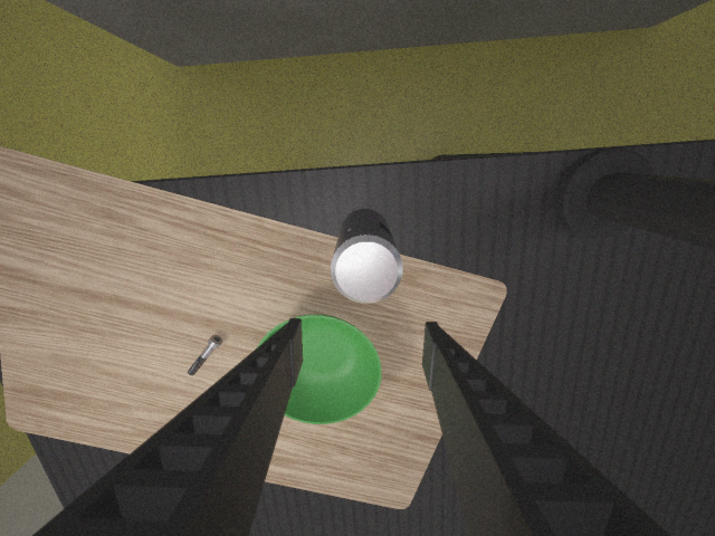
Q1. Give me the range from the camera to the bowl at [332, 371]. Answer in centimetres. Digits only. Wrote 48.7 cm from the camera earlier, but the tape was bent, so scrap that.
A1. 41.6

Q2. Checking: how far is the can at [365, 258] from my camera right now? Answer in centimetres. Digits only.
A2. 23.2

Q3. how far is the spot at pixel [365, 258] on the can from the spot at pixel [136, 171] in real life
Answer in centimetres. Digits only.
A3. 110.6

